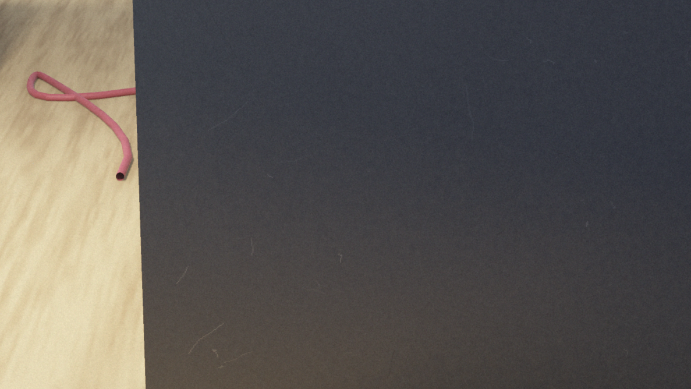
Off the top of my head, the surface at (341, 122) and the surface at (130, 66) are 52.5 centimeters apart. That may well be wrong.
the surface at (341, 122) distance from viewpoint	60.7 centimeters
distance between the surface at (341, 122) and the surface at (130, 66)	71.3 centimeters
